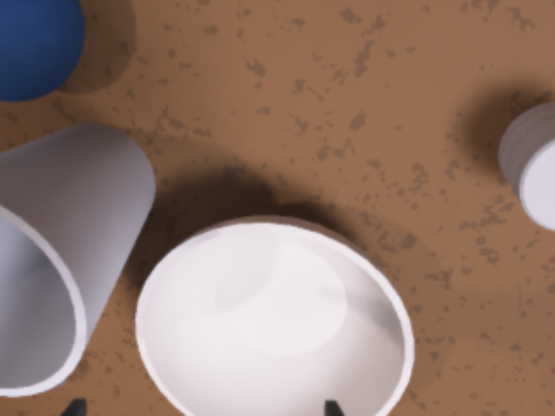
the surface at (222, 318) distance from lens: 26.6 cm.
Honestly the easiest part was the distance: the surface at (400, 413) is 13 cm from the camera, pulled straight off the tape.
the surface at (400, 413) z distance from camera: 13 cm.
